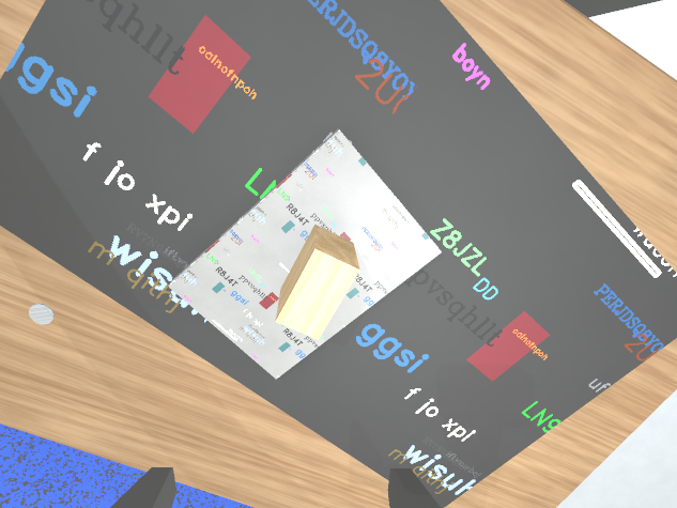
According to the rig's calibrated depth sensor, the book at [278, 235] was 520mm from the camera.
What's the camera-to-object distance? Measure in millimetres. 520mm.
